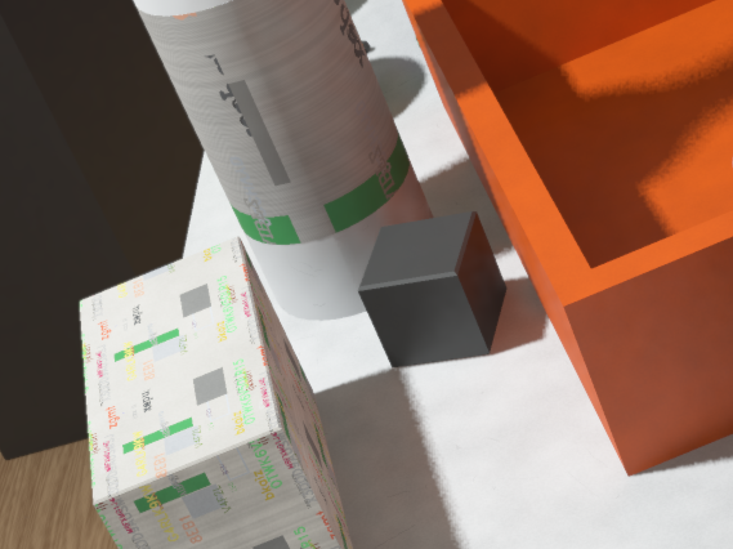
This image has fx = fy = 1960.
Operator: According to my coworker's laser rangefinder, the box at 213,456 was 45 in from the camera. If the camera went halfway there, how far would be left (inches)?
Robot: 22.5 in
